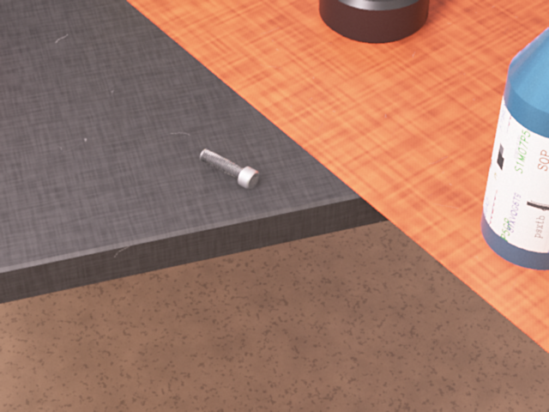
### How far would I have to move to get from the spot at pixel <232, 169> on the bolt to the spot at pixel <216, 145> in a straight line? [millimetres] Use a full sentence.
Measured point to point, the spot at pixel <232, 169> on the bolt and the spot at pixel <216, 145> are 35 mm apart.

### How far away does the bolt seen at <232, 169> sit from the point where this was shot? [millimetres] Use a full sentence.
The depth of the bolt seen at <232, 169> is 722 mm.

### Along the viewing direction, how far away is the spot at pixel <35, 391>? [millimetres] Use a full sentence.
The z-distance from the camera to the spot at pixel <35, 391> is 1558 mm.

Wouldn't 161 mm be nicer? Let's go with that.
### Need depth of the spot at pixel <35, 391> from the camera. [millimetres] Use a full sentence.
The z-distance from the camera to the spot at pixel <35, 391> is 1558 mm.

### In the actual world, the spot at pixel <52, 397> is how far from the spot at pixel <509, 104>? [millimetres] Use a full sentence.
From the spot at pixel <52, 397> to the spot at pixel <509, 104> it is 1061 mm.

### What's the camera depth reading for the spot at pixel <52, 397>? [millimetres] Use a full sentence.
The z-distance from the camera to the spot at pixel <52, 397> is 1551 mm.

